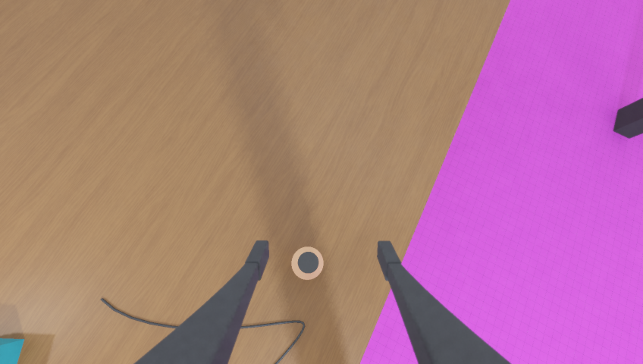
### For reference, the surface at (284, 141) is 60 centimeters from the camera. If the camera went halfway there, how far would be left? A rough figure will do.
30 centimeters.

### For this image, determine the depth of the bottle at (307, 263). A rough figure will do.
40 centimeters.

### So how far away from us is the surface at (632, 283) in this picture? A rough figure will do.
119 centimeters.

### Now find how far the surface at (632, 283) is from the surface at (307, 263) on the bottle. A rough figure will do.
154 centimeters.

